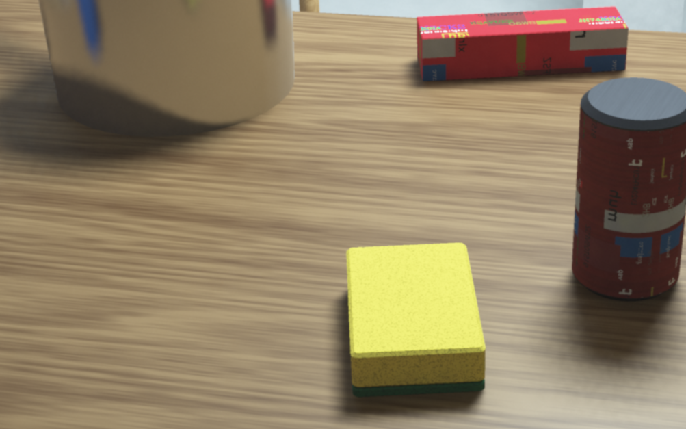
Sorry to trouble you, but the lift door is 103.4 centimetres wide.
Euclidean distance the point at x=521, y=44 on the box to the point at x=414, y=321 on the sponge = 40.1 centimetres
